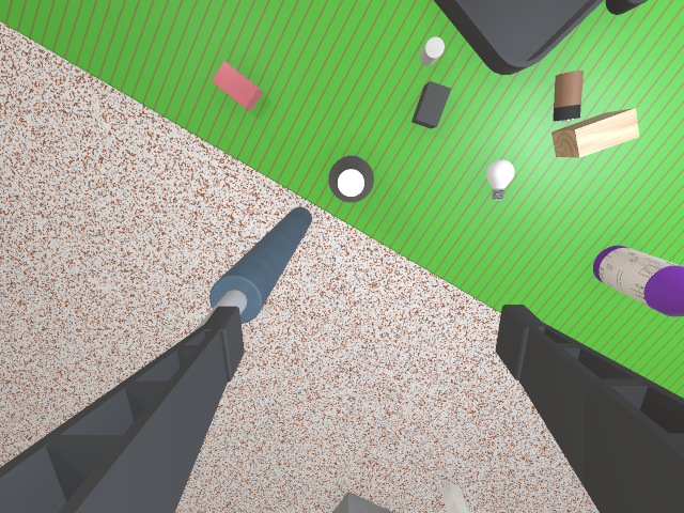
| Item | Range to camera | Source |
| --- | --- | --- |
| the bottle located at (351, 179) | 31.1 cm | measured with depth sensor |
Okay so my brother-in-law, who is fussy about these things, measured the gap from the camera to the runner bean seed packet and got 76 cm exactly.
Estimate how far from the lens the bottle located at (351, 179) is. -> 31.1 cm
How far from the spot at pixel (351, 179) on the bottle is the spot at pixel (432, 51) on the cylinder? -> 17.9 cm
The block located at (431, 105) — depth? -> 38.4 cm
